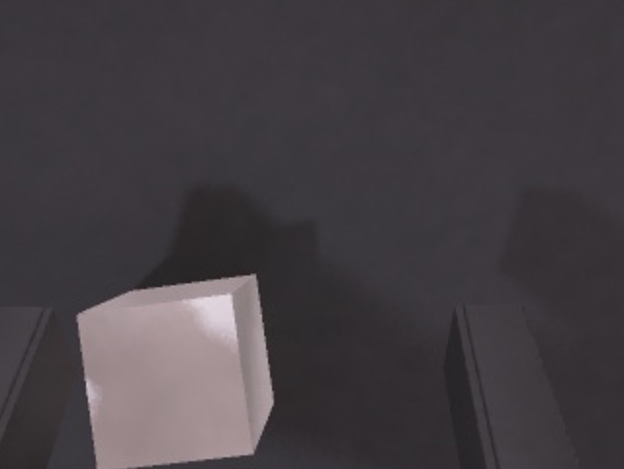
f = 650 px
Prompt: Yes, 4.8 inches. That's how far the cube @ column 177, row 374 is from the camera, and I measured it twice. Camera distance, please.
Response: Depth: 4.8 inches.

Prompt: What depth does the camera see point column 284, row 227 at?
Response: Depth: 5.8 inches.

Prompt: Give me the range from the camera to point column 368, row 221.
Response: 5.8 inches from the camera.

